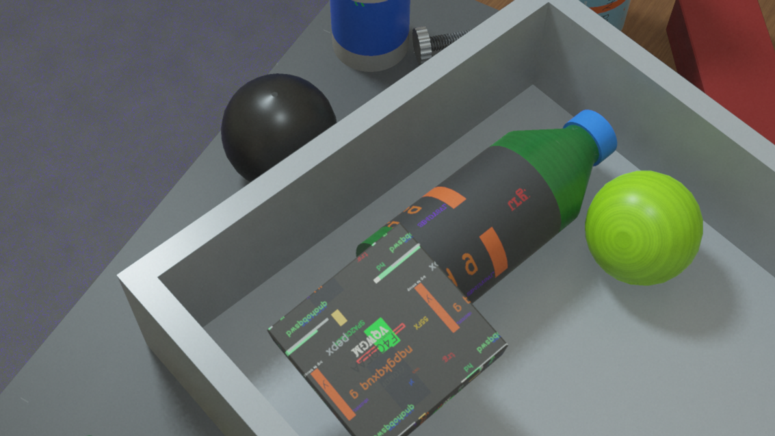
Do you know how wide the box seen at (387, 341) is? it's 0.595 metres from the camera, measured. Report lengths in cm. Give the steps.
Distance = 59.5 cm, as given
Endpoints: (320, 397), (455, 285)
Size in pixels = sqrt((455 - 320)**2 + (397 - 285)**2) = 175 px
Focal length ~ 1050 px
Real size = distance * size in pixels / focal length = 59.5 * 175 / 1050 = 9.9 cm
